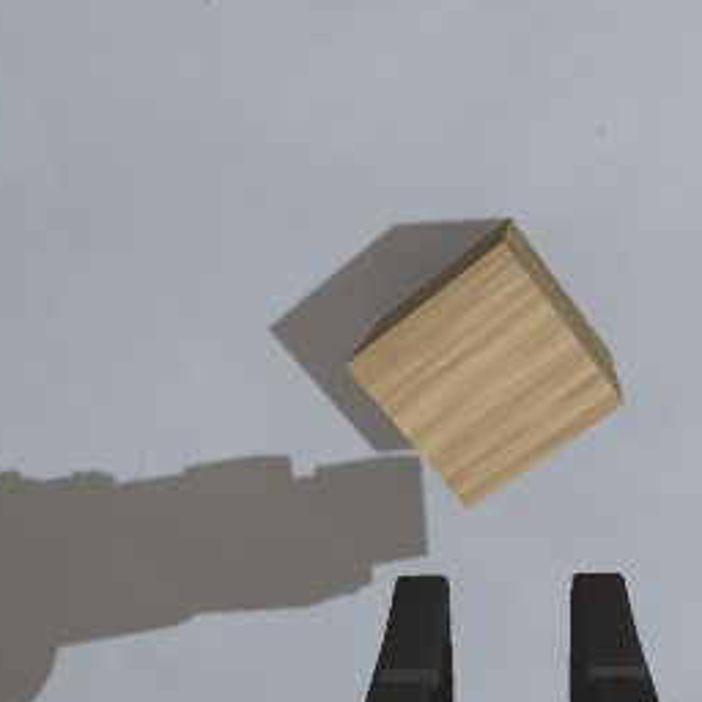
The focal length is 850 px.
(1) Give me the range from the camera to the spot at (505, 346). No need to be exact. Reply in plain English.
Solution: Its depth is about 13 centimetres.
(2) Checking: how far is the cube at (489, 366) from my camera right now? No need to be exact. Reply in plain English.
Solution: The depth is 13 centimetres.
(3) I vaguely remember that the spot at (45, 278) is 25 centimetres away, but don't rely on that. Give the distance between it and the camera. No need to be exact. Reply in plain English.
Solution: Close to 18 centimetres.
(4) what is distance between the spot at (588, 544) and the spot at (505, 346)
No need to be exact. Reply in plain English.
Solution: 6 centimetres or so.
